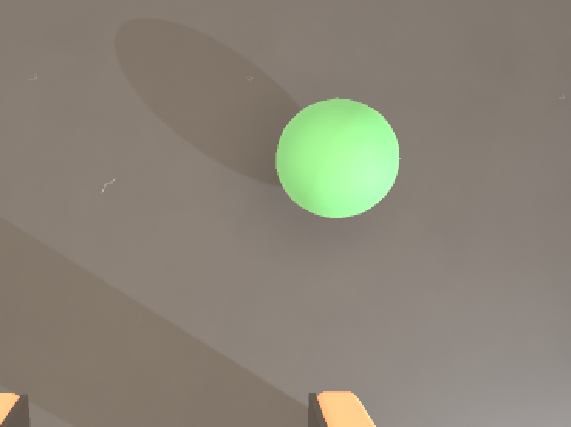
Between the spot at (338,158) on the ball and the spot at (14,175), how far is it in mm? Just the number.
154
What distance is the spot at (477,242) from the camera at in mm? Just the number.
274
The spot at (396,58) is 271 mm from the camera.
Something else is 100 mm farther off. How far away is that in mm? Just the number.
371
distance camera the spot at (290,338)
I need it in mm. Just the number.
237
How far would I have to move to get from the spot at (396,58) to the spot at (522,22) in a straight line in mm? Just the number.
89
